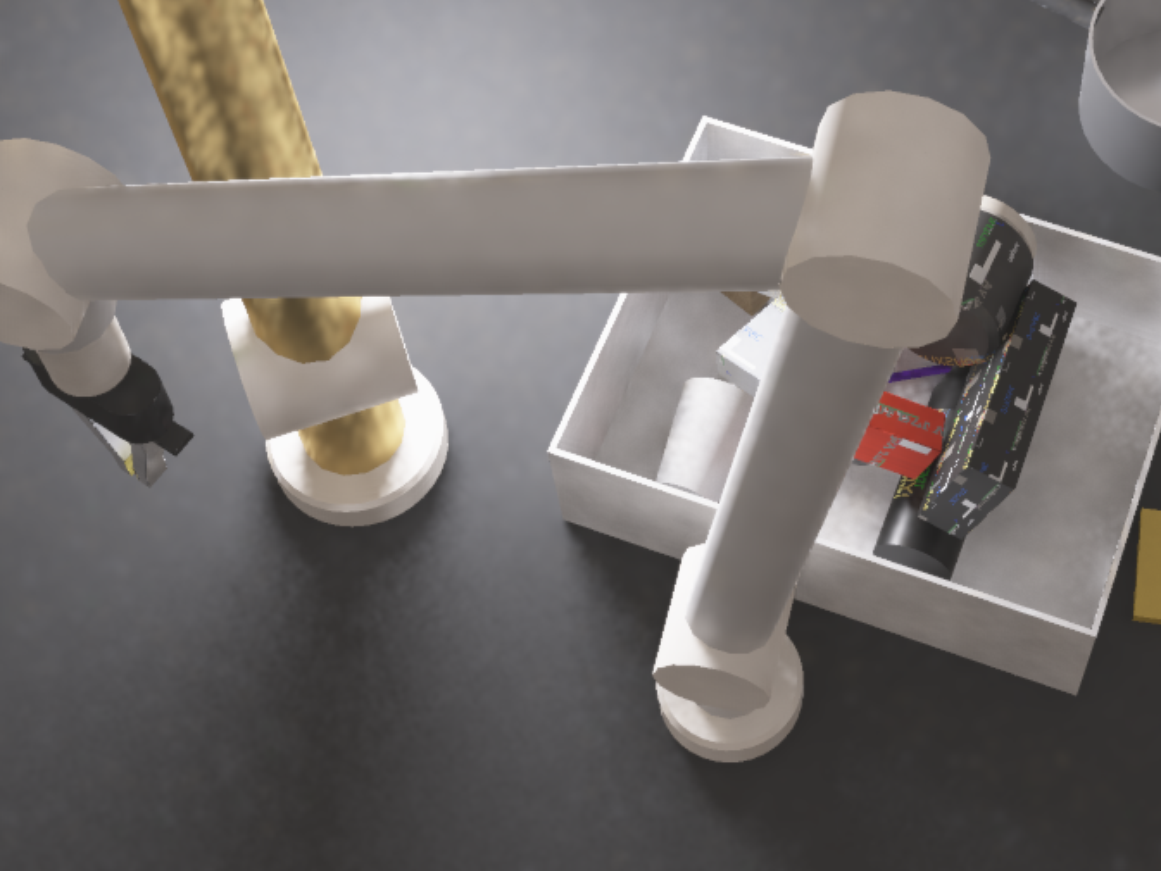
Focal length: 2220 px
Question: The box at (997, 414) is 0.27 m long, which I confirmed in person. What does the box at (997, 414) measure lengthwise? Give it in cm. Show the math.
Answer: Actual size = 27.0 cm, as given
There's nothing to calculate: the length is 27.0 cm.
